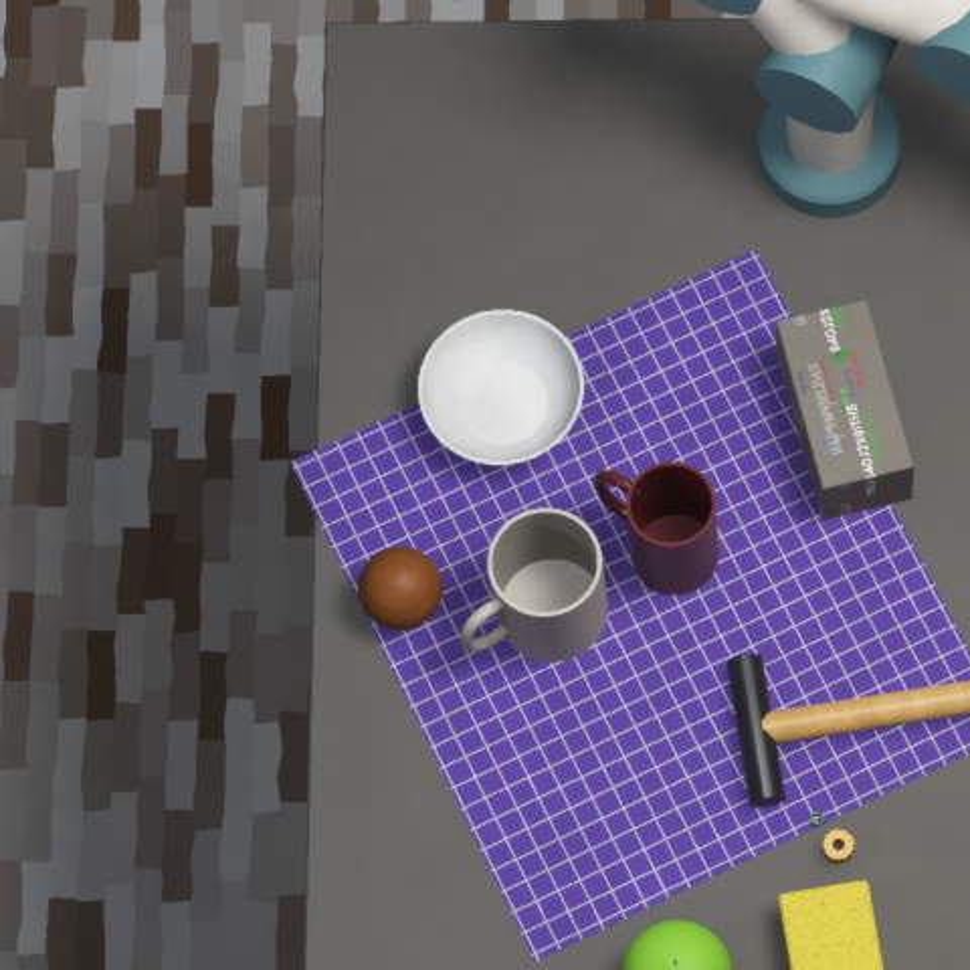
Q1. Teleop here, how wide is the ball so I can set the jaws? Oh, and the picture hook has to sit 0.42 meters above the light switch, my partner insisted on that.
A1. The ball: about 0.06 meters.

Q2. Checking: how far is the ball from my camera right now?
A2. 3.42 meters or so.

